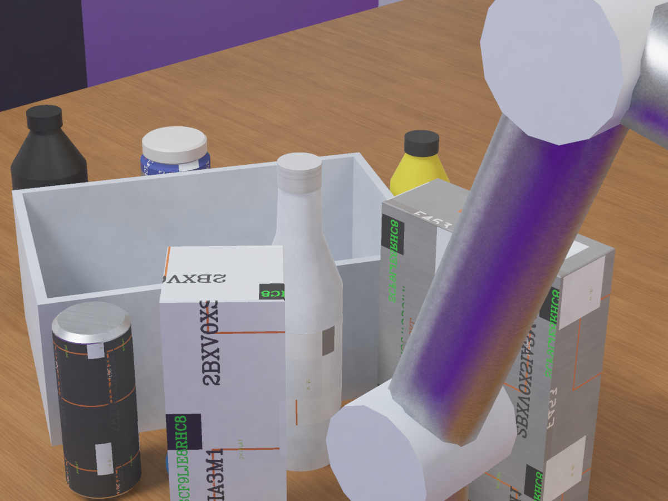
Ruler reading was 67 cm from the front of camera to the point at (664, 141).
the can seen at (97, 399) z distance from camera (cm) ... 110.7
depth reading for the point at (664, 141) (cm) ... 67
